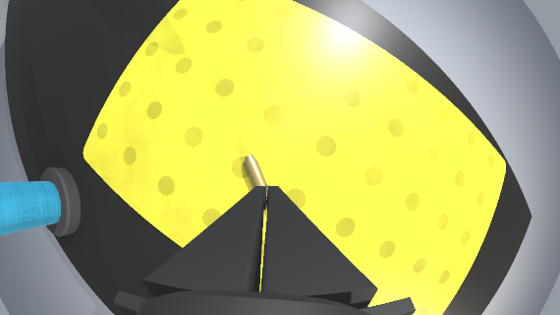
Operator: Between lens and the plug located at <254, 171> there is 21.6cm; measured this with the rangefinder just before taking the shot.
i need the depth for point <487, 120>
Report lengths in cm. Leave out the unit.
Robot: 116.2
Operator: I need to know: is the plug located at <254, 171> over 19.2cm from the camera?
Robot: yep
